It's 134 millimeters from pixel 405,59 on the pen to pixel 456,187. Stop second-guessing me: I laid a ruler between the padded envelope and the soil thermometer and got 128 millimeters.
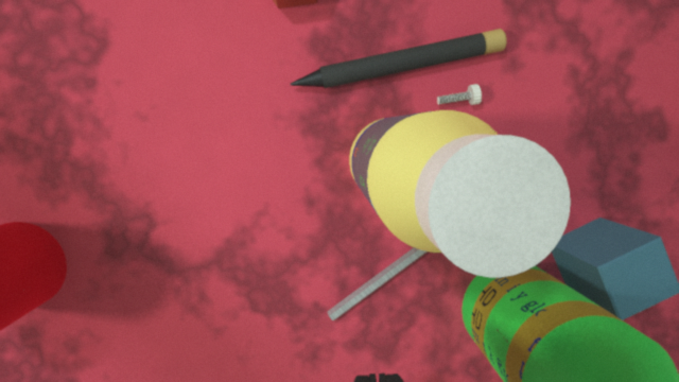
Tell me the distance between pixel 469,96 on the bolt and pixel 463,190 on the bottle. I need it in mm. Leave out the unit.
141
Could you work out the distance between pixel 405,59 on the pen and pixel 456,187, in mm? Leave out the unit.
134
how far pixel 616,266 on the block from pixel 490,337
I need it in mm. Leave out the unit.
63
